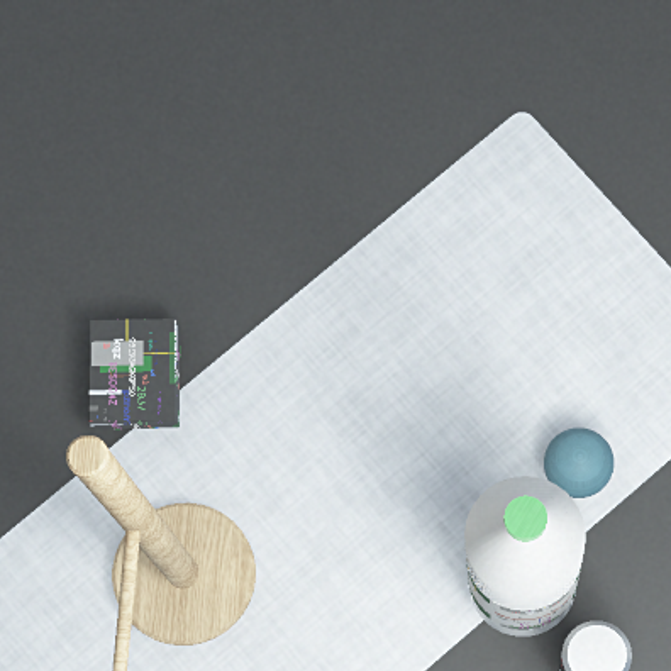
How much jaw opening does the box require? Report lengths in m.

0.07m.

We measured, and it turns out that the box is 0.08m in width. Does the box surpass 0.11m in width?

No.

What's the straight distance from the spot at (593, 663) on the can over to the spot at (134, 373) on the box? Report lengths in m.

0.51m.

